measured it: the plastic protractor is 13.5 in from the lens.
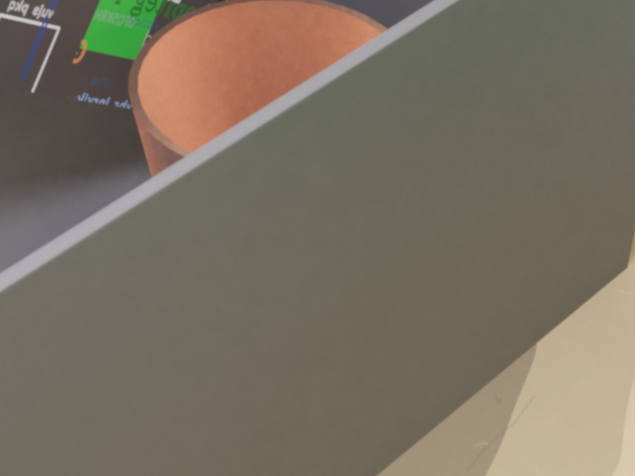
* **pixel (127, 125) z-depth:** 25.2 in.
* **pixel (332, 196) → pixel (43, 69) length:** 5.5 in.
